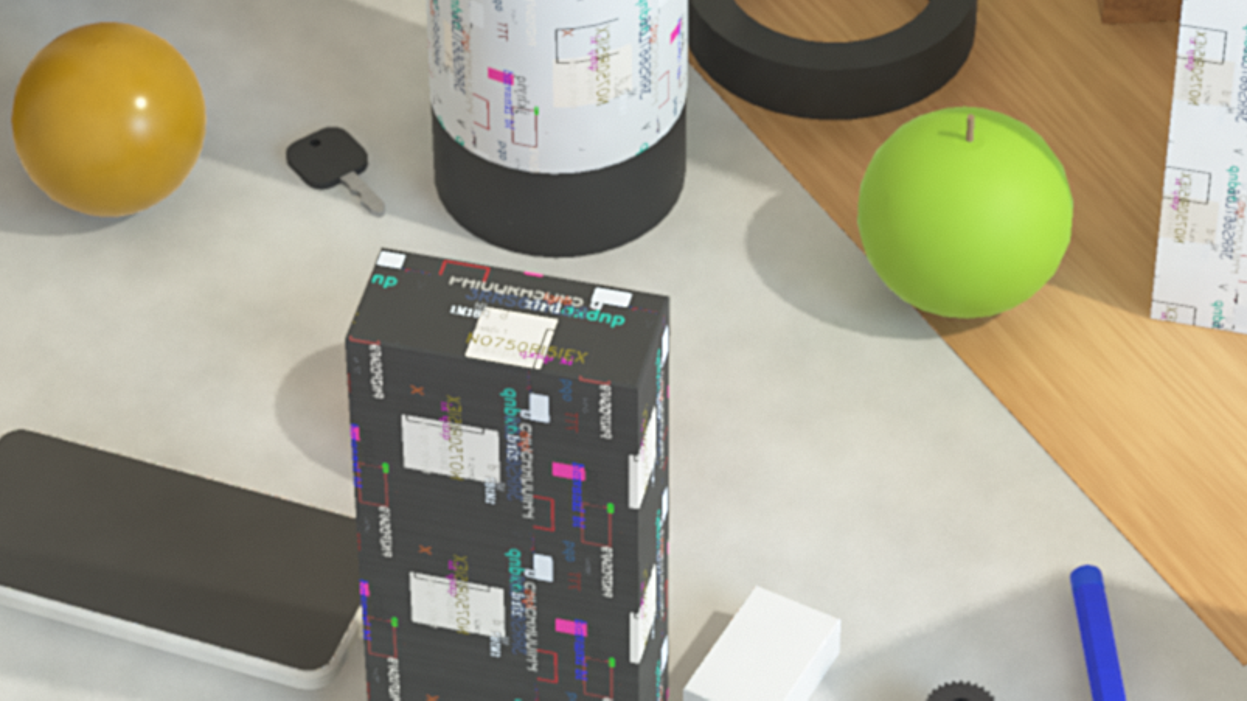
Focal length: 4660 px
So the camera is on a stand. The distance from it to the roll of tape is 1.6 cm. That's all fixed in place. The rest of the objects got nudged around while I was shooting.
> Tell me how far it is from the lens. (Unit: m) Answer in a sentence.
About 1.6 m, going by the photo. Is 1.6 cm a typo?
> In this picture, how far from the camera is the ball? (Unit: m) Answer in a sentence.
It's roughly 1.6 m from the lens.
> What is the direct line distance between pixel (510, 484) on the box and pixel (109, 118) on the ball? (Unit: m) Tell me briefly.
About 0.3 m.
